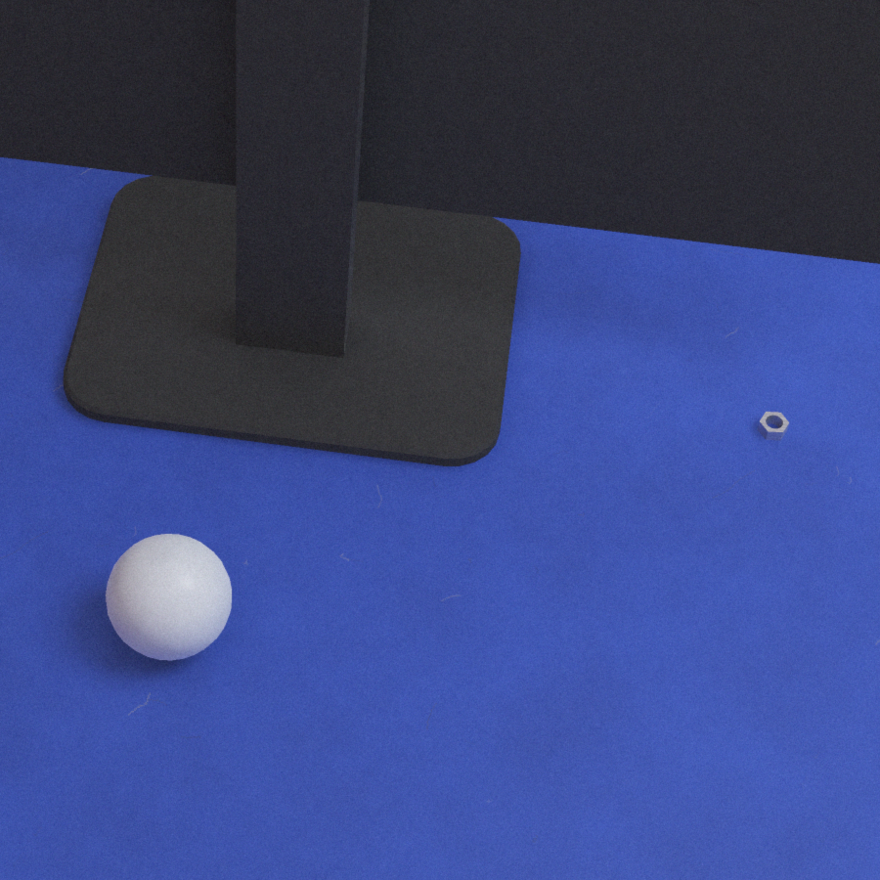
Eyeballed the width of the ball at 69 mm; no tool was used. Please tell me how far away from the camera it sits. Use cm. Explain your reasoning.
True size ≈ 5.6 cm
Opposite edges: (106, 596), (231, 596)
Size in pixels = 231 − 106 = 125 px
Focal length ≈ 2200 px
Depth = focal length × true size ÷ size in pixels = 2200 × 5.6 ÷ 125 = 98.6 cm
